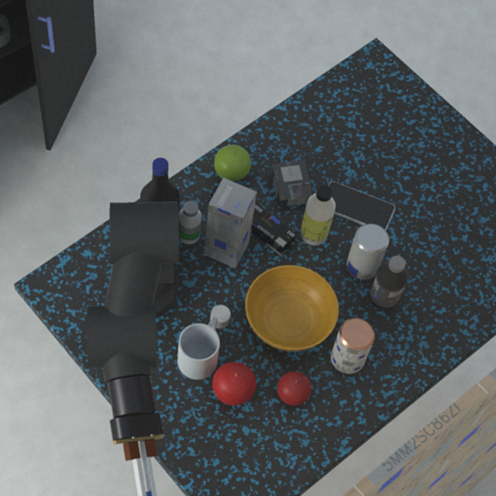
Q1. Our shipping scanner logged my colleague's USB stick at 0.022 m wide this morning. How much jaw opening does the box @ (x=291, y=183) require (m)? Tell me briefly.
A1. For the box @ (x=291, y=183), the width is 0.07 m.

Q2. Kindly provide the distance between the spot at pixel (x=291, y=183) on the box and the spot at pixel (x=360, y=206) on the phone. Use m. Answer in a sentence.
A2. A string stretched from the spot at pixel (x=291, y=183) on the box to the spot at pixel (x=360, y=206) on the phone would measure 0.15 m.

